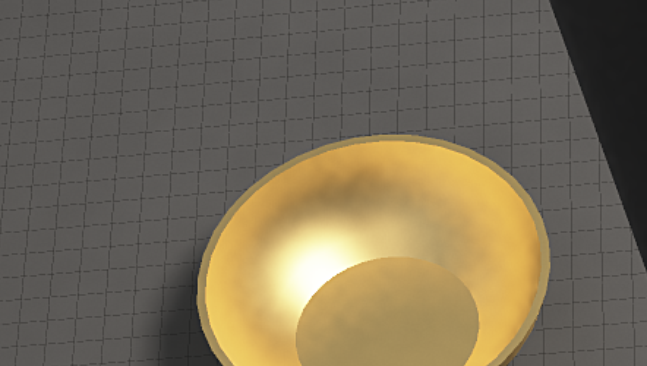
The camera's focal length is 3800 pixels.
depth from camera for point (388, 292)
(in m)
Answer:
1.31 metres
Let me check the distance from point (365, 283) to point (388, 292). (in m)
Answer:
0.01 metres
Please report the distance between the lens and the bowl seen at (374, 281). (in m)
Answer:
1.32 metres
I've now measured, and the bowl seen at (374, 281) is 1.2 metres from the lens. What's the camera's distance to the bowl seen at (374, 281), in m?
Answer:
1.2 metres
